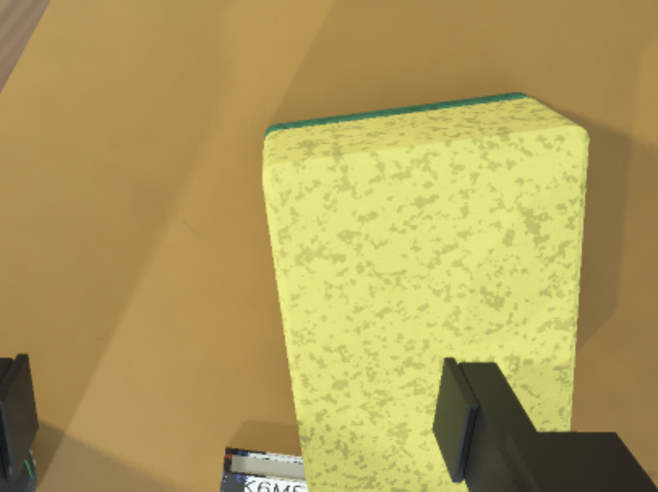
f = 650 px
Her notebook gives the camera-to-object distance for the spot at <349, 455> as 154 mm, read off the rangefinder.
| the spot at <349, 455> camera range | 154 mm |
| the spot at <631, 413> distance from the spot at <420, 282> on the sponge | 100 mm |
